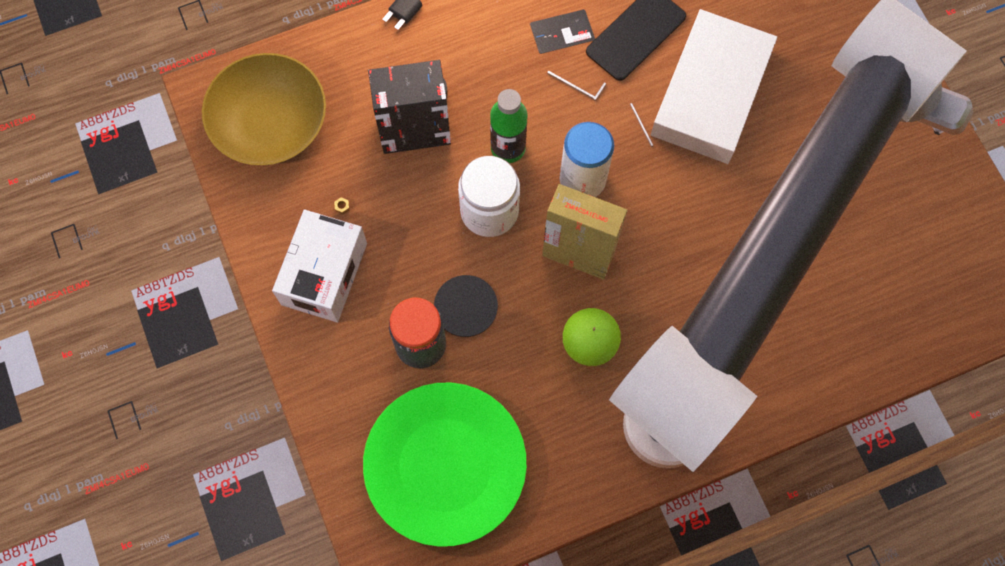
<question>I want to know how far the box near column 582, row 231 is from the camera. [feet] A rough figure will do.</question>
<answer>Estimated at 5 ft.</answer>
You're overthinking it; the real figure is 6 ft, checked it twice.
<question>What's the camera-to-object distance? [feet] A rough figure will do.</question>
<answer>The depth is 6 ft.</answer>
